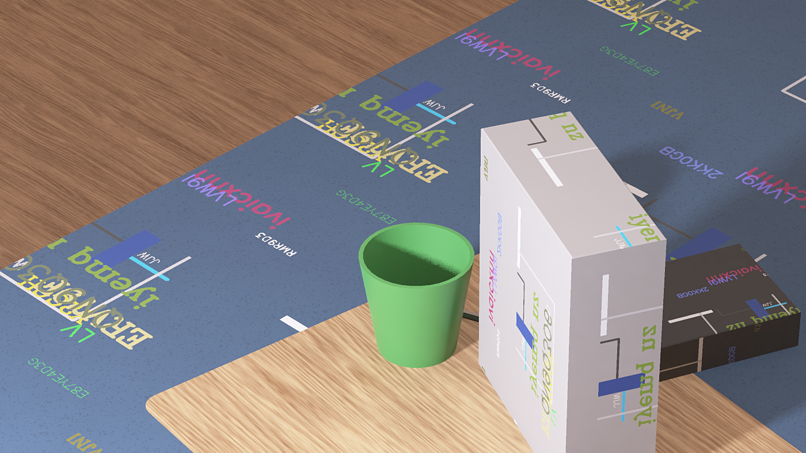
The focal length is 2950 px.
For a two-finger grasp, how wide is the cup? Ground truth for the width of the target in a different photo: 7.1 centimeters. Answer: 7 centimeters.
